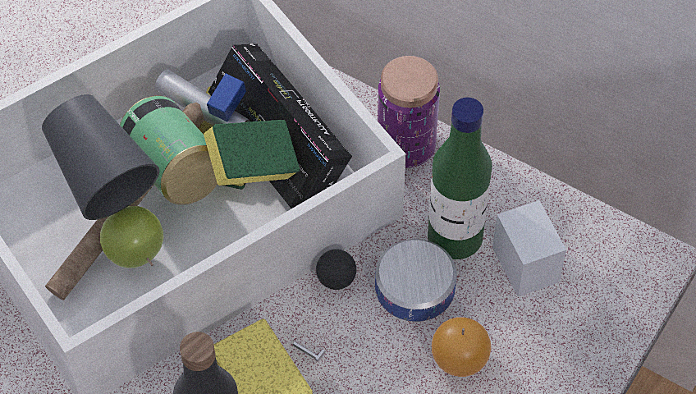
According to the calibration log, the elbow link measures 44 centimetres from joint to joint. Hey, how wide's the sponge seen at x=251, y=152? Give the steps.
Depth ~ 165.5 cm
Edges: (248, 122), (254, 181)
Apparent size = sqrt((254 - 248)**2 + (181 - 122)**2) = 59 px
Focal length ~ 1590 px
Physical size = depth * apparent size / focal length = 165.5 * 59 / 1590 = 6.1 cm
